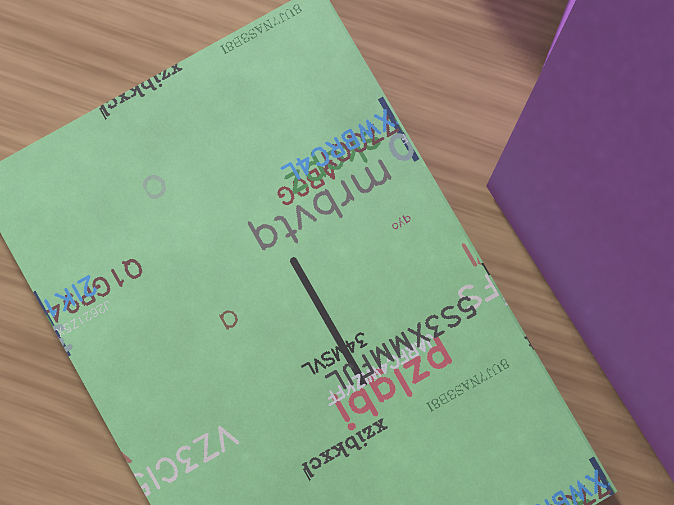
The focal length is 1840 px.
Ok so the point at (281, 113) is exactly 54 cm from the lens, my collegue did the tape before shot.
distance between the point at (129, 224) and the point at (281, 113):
5 cm
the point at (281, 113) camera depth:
54 cm
